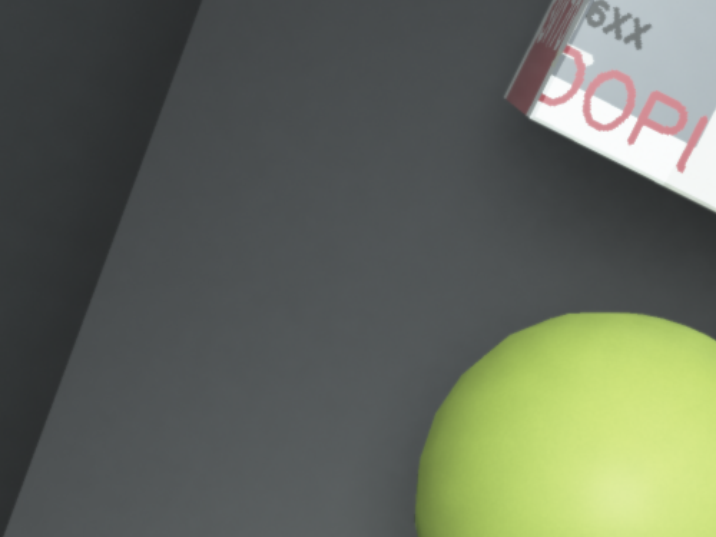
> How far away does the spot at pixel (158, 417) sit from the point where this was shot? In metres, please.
Around 0.639 m.
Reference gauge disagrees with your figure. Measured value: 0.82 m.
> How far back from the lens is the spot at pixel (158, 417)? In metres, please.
The depth is 0.82 m.
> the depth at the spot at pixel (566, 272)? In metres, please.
The camera is 0.831 m from the spot at pixel (566, 272).
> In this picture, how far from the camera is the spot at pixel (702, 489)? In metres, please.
It's 0.657 m away.
